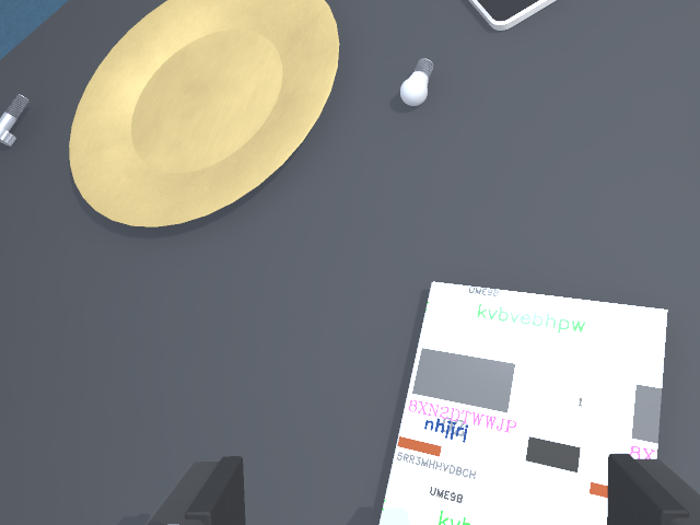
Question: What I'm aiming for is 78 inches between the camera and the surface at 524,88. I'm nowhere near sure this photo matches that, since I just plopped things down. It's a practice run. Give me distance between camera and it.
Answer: I'd say 14.6 inches.

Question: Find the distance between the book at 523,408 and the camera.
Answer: Maybe 11.2 inches.

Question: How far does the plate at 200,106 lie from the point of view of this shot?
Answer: I'd estimate 18.6 inches.

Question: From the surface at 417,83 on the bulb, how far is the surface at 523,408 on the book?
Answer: They're about 8.8 inches apart.

